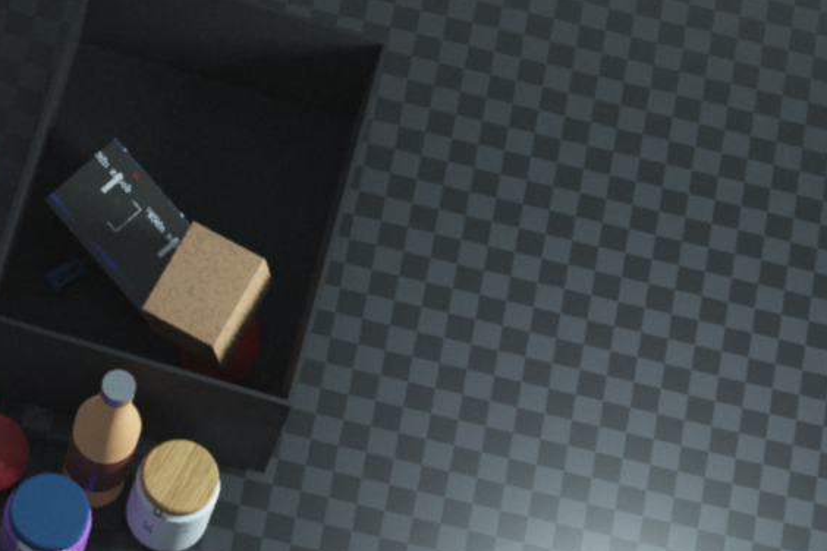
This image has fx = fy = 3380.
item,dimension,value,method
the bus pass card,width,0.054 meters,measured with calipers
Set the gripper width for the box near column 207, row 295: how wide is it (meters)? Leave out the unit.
0.1
